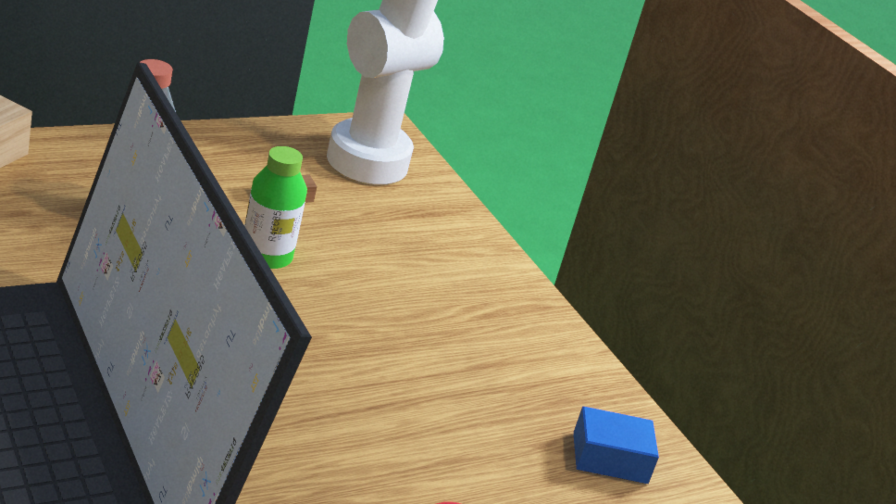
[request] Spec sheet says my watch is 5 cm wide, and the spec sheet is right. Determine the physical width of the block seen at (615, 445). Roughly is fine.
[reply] 7 cm
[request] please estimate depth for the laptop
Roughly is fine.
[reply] 108 cm
